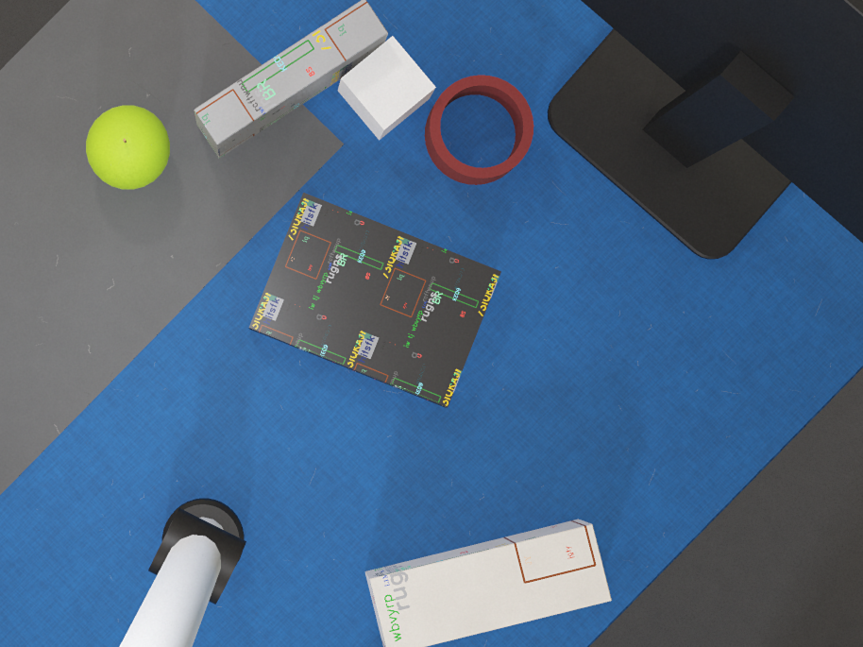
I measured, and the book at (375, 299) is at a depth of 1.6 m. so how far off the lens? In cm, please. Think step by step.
Depth ~ 160.0 cm, as given
No estimate is needed, so the answer is 160.0 cm.
